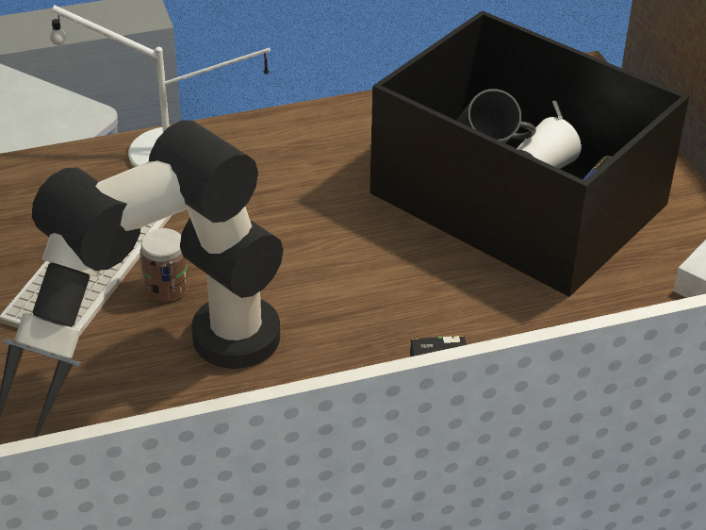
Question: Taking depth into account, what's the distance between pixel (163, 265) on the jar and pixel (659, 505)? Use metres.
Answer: around 0.84 meters

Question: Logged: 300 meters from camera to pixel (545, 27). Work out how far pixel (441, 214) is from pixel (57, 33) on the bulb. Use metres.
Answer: around 0.7 meters

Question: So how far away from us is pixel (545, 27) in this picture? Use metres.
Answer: About 4.17 meters, going by the photo. Is 300 meters a typo?

